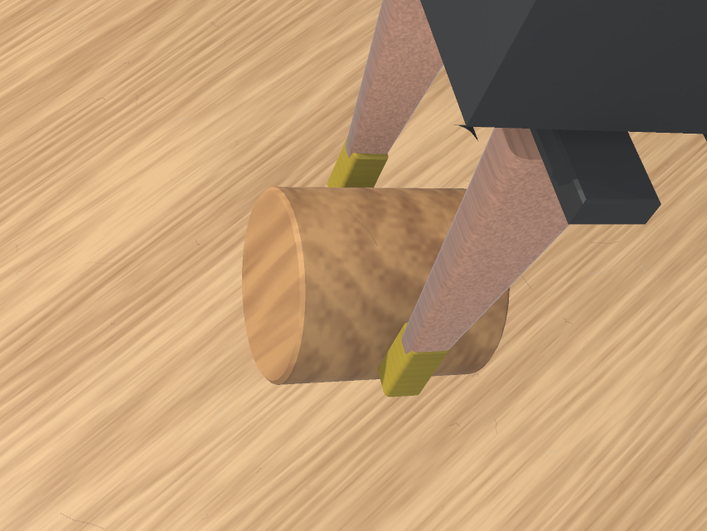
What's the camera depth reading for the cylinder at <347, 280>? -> Depth: 244 millimetres.
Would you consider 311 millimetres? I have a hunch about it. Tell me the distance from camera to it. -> It's roughly 244 millimetres from the lens.
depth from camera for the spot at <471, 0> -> 168 millimetres, roughly.
